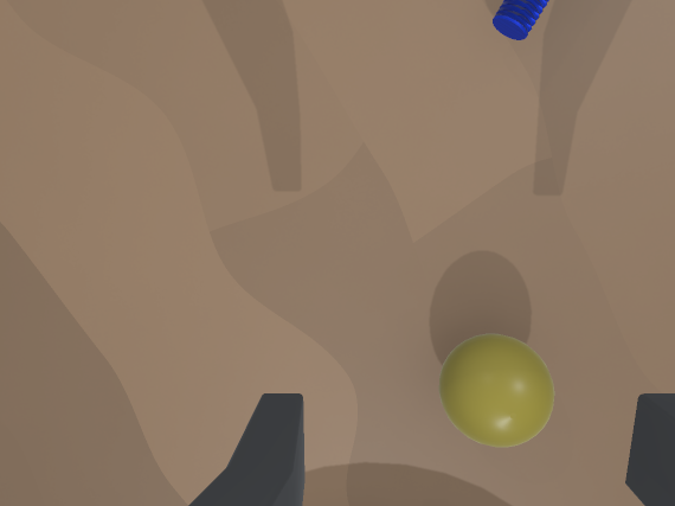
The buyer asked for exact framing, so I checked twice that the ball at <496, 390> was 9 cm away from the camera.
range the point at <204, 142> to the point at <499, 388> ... 8 cm
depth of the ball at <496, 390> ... 9 cm
